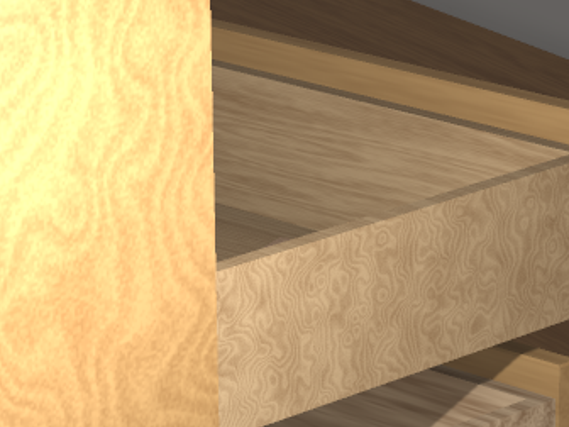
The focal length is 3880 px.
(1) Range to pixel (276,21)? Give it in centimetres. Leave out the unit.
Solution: 585
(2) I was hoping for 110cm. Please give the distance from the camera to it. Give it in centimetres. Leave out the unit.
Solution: 585
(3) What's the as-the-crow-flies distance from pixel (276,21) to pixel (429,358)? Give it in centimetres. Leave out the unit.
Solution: 440
